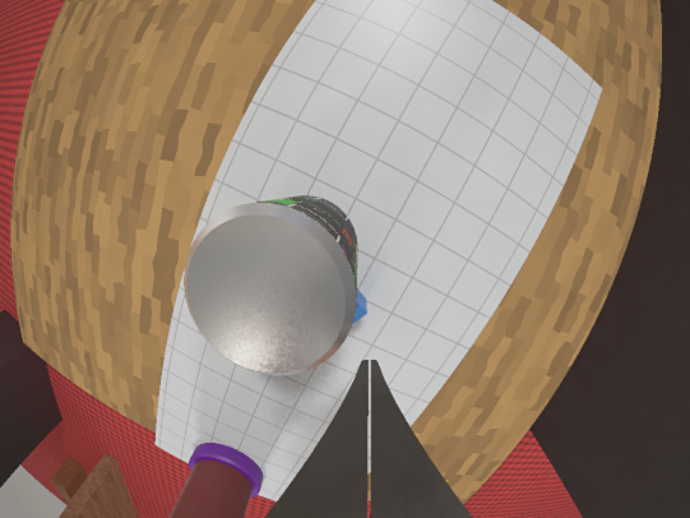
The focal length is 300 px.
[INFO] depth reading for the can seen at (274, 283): 111 mm.
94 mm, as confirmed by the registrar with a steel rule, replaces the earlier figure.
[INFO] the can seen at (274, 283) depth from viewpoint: 94 mm.
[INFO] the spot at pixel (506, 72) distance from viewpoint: 153 mm.
